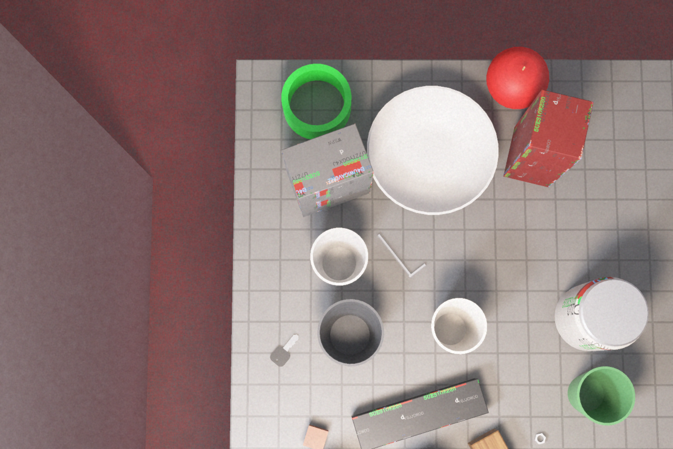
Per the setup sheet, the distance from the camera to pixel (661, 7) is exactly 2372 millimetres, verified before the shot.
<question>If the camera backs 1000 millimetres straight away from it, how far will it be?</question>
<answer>That comes to 3372 millimetres.</answer>
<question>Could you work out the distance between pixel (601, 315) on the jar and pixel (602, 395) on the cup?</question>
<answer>169 millimetres</answer>
